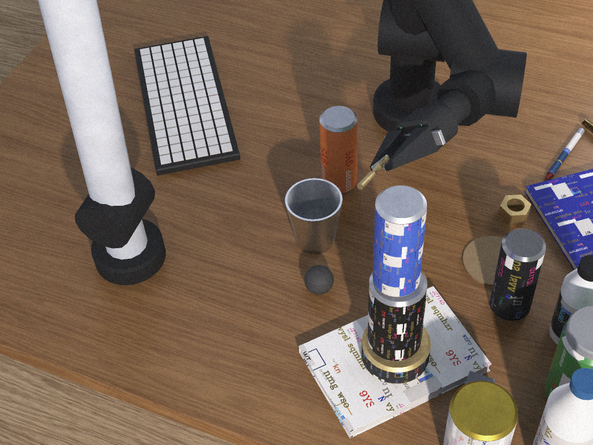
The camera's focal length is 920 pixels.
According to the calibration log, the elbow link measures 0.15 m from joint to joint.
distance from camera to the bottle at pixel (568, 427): 0.953 m
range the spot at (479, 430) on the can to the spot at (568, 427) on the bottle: 0.092 m
